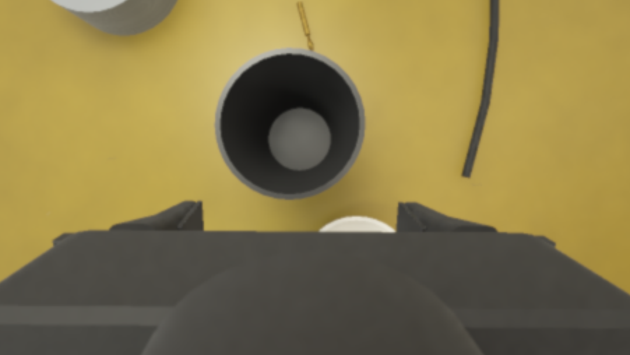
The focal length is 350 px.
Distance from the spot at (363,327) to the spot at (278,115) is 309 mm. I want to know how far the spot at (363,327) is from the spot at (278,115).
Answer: 309 mm
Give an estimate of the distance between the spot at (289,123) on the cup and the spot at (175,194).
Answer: 137 mm
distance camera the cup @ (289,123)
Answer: 342 mm
